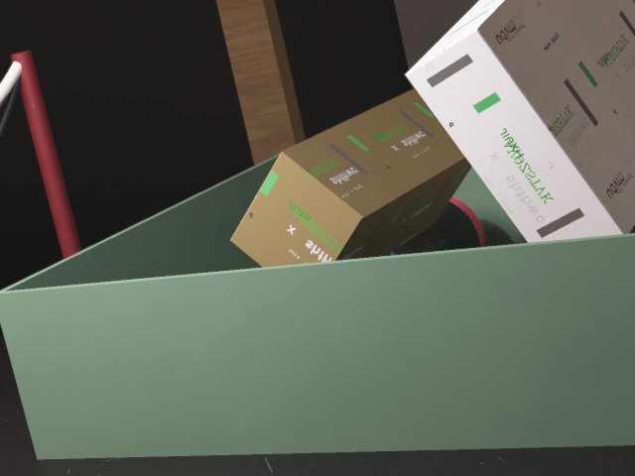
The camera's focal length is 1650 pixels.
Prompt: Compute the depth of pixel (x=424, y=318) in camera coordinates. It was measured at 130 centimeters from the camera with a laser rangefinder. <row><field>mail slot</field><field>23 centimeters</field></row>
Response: 130 centimeters

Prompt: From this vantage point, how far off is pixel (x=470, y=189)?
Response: 184.9 centimeters

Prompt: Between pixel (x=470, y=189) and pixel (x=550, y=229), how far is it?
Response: 46.4 centimeters

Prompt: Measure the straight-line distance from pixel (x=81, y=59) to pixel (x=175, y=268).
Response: 487.7 centimeters

